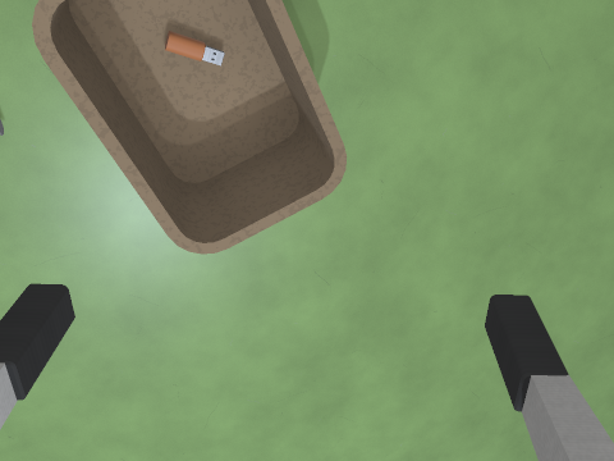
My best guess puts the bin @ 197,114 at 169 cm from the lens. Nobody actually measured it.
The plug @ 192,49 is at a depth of 34 cm.
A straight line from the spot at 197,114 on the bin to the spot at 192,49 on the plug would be 5 cm long.
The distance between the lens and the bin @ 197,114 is 37 cm.
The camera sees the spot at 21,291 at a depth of 40 cm.
